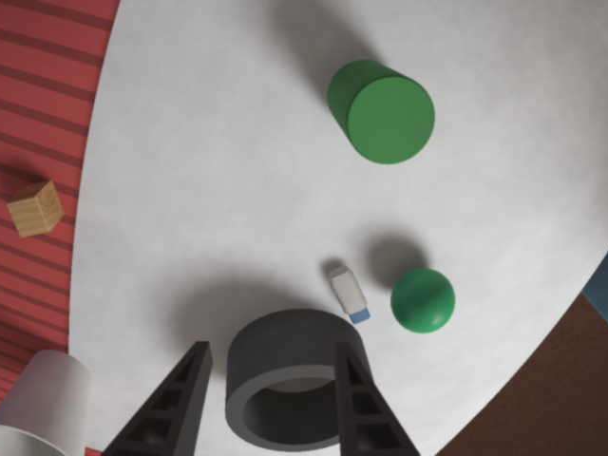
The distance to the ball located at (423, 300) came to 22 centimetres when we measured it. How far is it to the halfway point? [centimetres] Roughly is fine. 11 centimetres
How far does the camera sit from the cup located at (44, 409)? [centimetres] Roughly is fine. 21 centimetres
